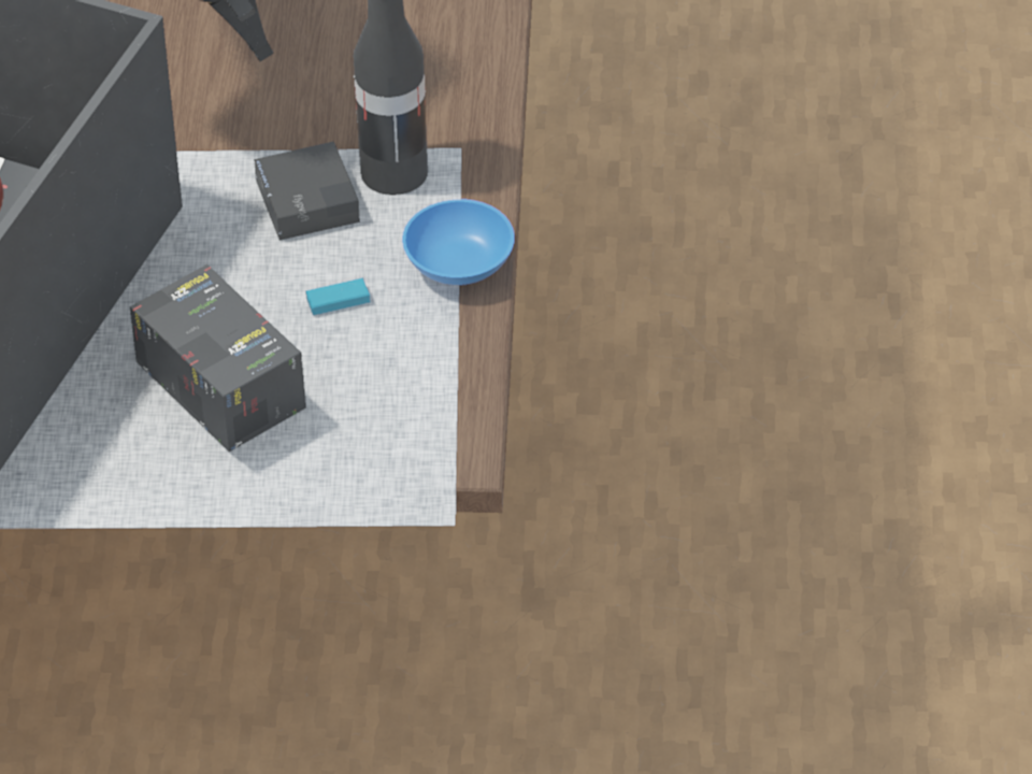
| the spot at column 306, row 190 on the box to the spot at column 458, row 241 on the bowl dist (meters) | 0.14 |
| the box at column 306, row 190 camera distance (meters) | 3.47 |
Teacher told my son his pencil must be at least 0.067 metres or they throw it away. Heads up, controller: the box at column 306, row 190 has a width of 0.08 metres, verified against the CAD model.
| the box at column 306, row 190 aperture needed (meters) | 0.08 |
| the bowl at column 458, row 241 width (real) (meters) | 0.1 |
